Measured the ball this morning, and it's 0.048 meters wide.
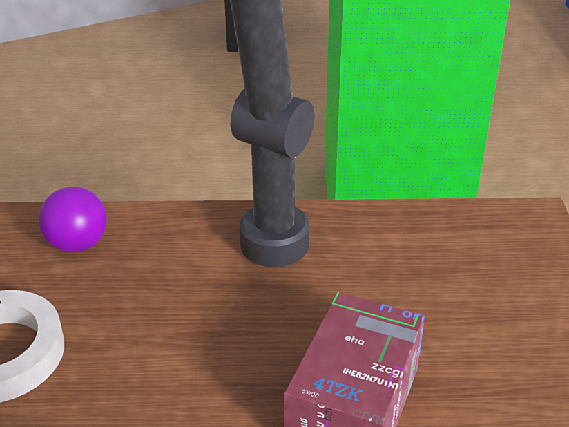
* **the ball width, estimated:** 0.048 meters
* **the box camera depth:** 0.463 meters
